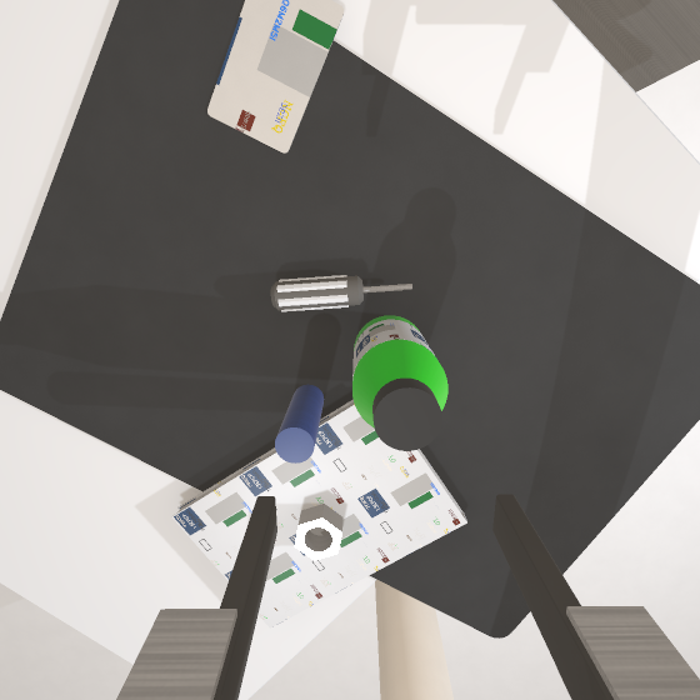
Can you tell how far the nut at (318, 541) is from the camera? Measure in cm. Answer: 31.9 centimetres
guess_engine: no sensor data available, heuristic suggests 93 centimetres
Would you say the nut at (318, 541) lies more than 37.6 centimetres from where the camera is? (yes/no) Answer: no
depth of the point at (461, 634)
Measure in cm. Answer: 135.3 centimetres
